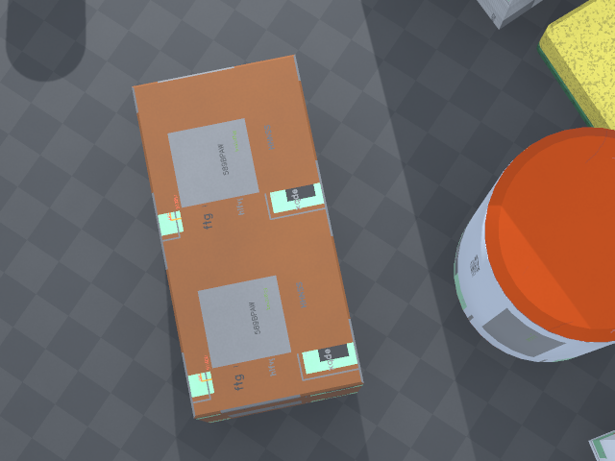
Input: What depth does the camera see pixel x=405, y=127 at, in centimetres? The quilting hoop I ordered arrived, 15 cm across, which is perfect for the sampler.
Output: 57.3
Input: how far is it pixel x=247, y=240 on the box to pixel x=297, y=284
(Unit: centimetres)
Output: 2.4
